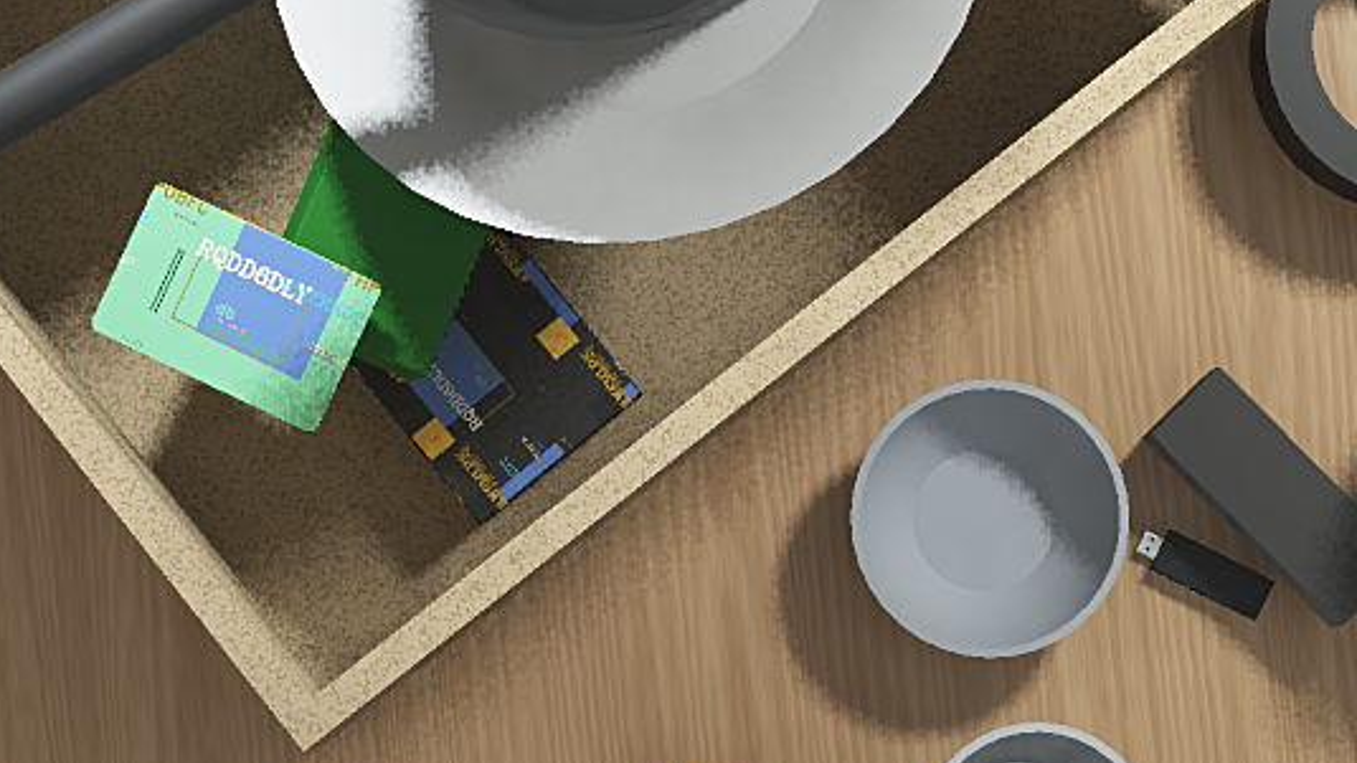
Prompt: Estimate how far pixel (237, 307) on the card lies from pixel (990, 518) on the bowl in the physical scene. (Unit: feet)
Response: 0.9 feet.

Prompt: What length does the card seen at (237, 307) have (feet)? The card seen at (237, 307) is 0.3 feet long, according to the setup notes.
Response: 0.3 feet.

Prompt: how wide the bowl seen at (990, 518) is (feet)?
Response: 0.3 feet.

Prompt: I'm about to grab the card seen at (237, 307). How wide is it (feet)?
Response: 0.2 feet.

